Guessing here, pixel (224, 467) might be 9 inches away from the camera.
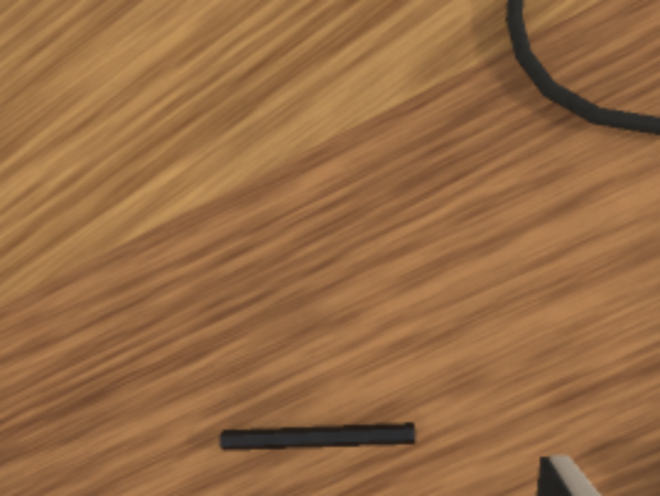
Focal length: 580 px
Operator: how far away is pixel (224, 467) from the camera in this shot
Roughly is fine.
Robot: 8 inches
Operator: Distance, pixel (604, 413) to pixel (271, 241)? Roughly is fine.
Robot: 5 inches
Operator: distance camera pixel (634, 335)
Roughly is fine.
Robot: 7 inches
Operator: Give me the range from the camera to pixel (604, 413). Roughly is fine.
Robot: 7 inches
